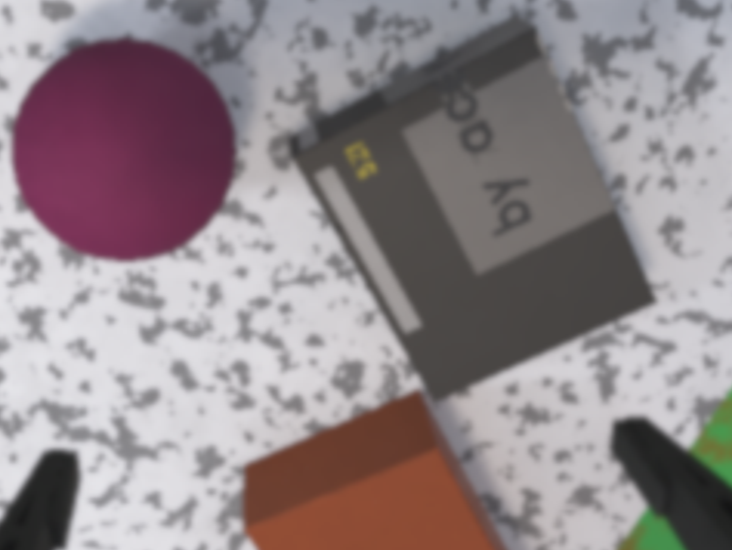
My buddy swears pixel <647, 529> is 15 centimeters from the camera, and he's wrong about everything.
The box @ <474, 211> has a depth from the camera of 27 centimeters.
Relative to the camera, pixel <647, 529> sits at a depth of 37 centimeters.
